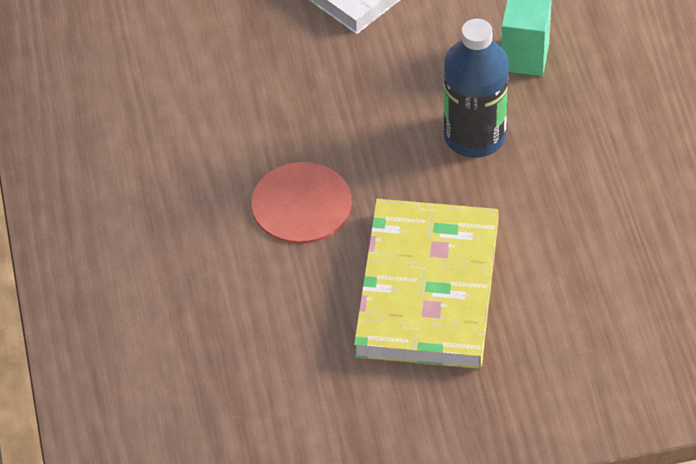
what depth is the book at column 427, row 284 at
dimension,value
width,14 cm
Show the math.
True size = 14.0 cm (from the question)
Edge pixels: (365, 276), (489, 290)
Size in the image = sqrt((489 - 365)**2 + (290 - 276)**2) = 125 px
Focal length ~ 2550 px
Depth = focal length * true size / size in the image = 2550 * 14.0 / 125 = 285.6 cm
